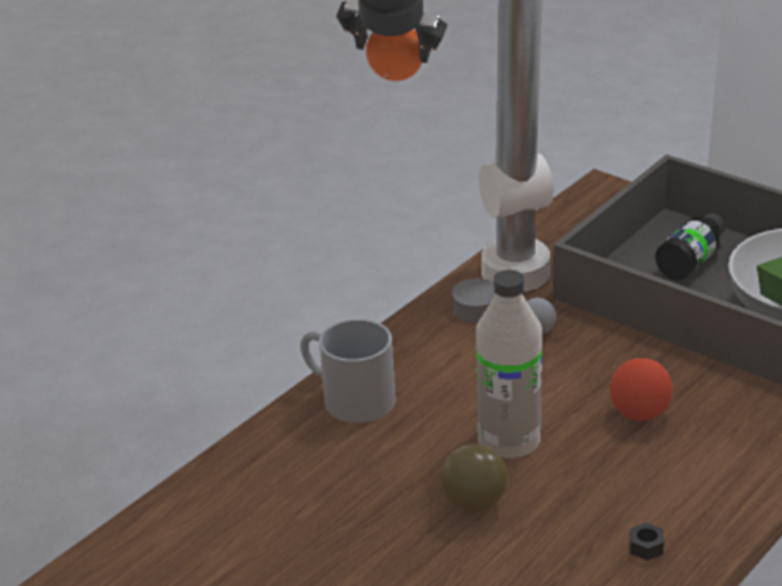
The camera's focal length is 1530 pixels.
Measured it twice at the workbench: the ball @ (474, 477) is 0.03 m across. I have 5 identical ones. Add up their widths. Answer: 0.15 m
